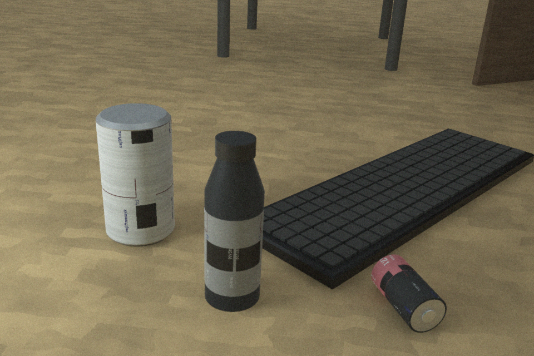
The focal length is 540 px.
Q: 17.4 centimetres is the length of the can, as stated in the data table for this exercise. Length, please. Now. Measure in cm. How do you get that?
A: Actual size ~ 17.4 cm, as given
No estimate is needed, so the answer is 17.4 cm.
